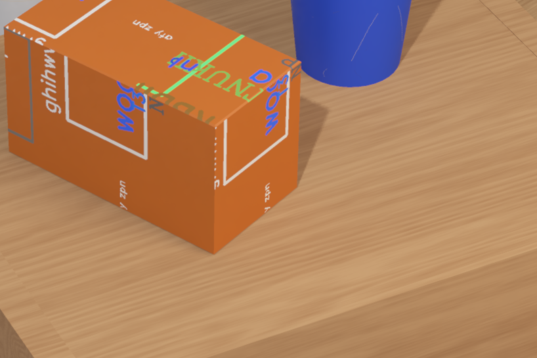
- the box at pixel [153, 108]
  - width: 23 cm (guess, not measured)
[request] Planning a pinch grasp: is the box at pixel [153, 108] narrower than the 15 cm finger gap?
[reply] Yes.
